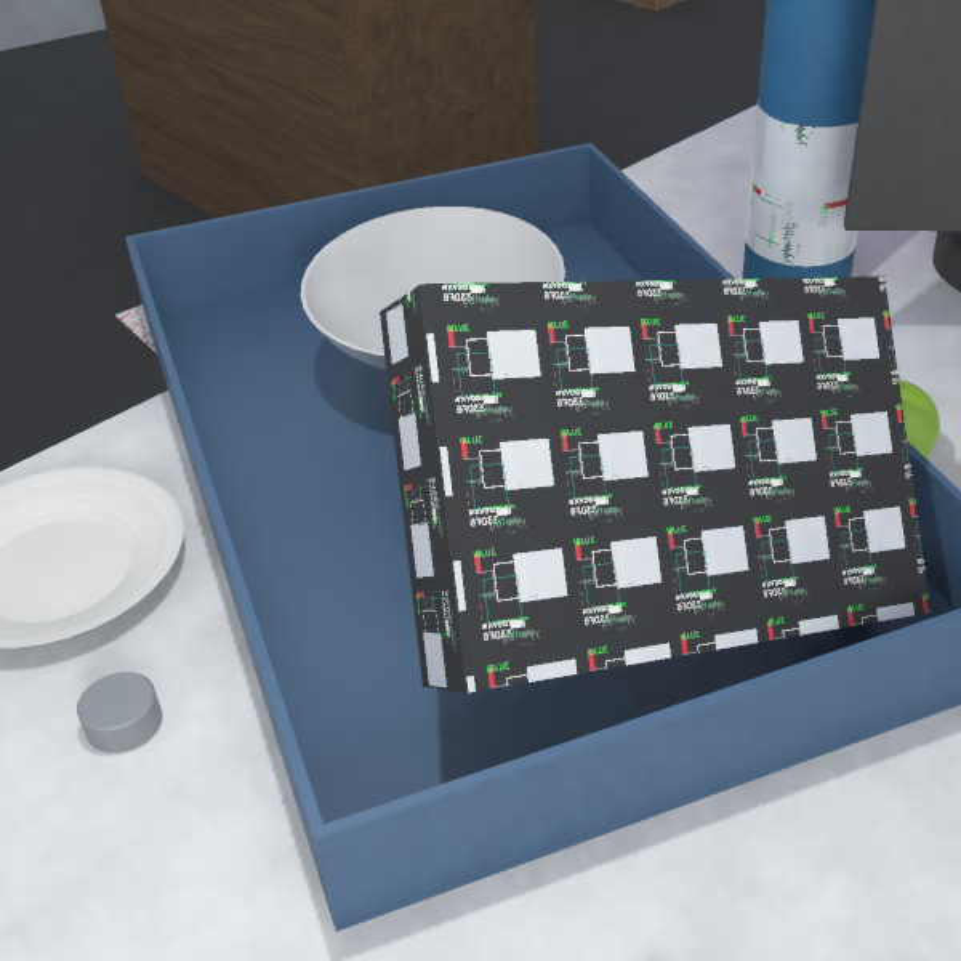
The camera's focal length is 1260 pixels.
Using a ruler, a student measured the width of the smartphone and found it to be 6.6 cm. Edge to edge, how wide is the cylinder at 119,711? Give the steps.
Distance from the camera ~ 68.1 cm
Edge pixels: (82, 726), (157, 698)
Size in the image = sqrt((157 - 82)**2 + (726 - 698)**2) = 80 px
Actual size = distance from the camera * size in the image / focal length = 68.1 * 80 / 1260 = 4.3 cm
